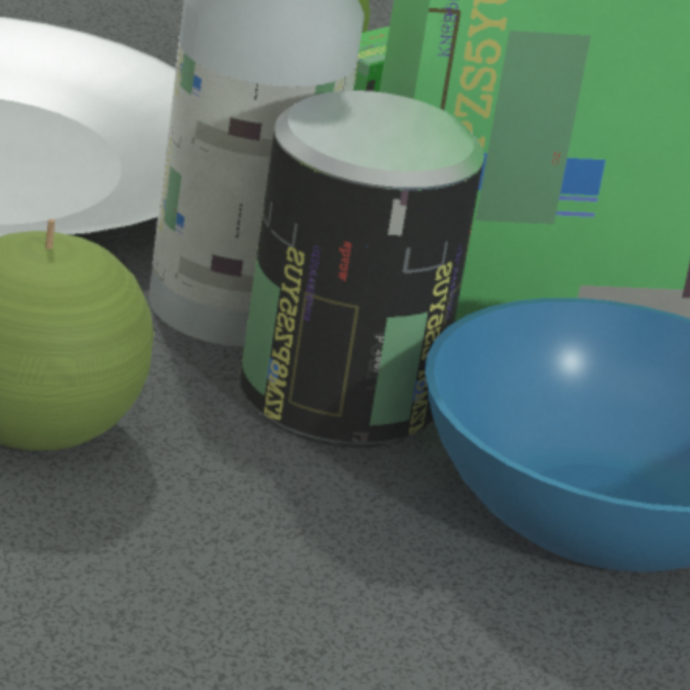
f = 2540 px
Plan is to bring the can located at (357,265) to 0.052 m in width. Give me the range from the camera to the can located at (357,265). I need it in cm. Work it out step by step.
True size ≈ 7.3 cm
Edge pixels: (256, 255), (461, 283)
Size in pixels = √((461 - 256)² + (283 - 255)²) = 207 px
Depth = focal length · true size / size in pixels = 2540 · 7.3 / 207 = 89.6 cm
